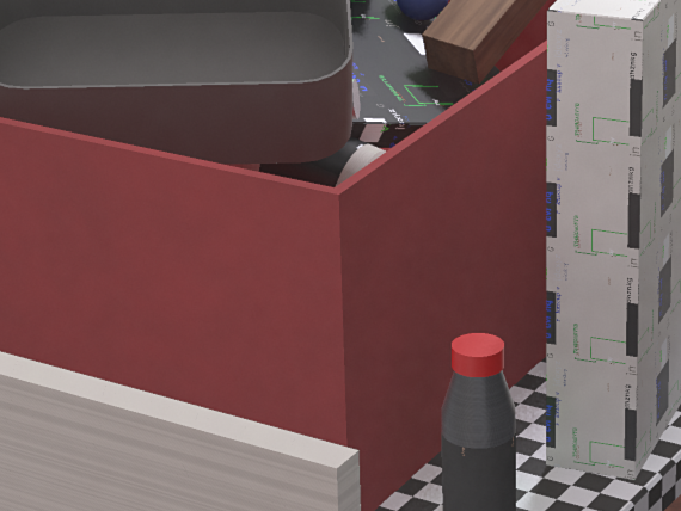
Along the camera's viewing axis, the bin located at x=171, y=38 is 183 centimeters out.
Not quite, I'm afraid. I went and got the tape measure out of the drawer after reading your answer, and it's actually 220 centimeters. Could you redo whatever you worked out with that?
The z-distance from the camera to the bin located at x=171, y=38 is 220 centimeters.
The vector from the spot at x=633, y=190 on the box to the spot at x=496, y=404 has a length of 19 centimeters.
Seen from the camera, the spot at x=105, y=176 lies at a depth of 194 centimeters.
